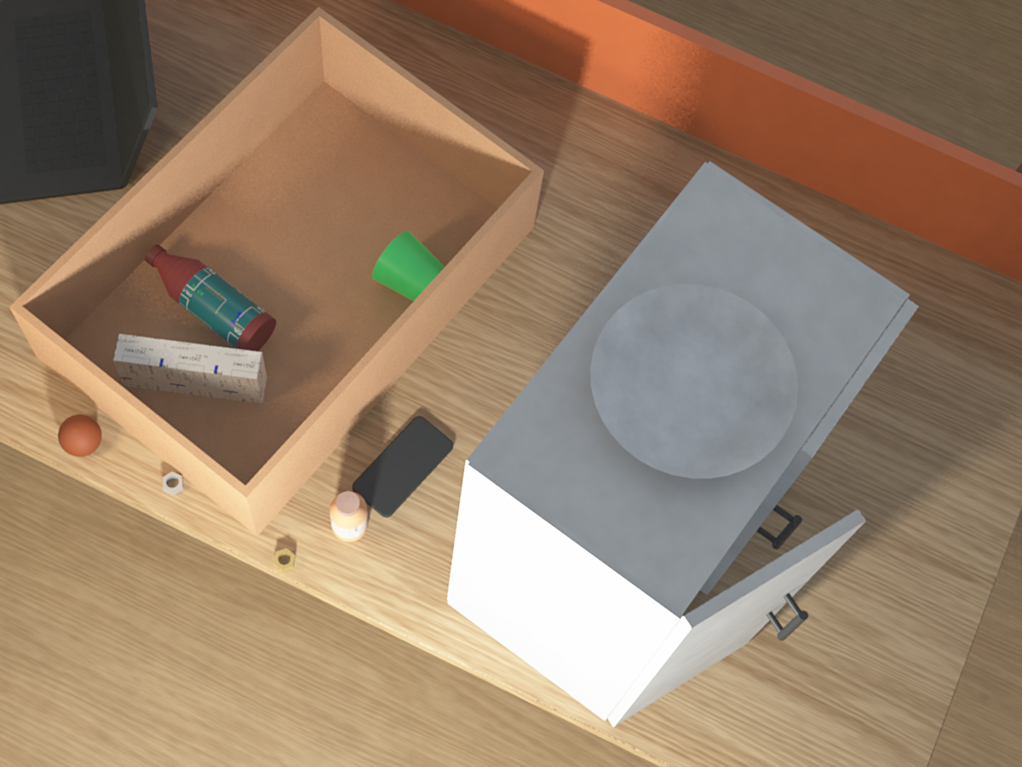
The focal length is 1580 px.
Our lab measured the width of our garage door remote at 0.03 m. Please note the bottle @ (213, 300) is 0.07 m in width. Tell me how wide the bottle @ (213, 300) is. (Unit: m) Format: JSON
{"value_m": 0.07}
